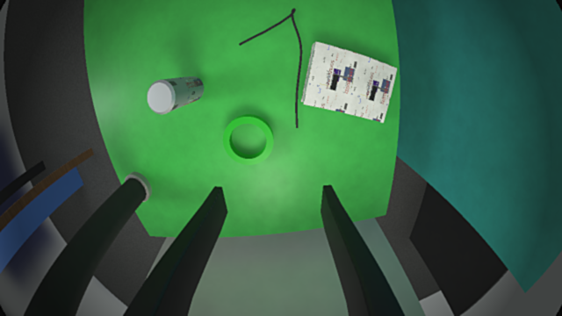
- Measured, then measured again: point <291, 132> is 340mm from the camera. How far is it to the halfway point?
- It works out to 170mm.
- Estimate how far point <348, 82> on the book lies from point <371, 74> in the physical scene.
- Straight line: 45mm.
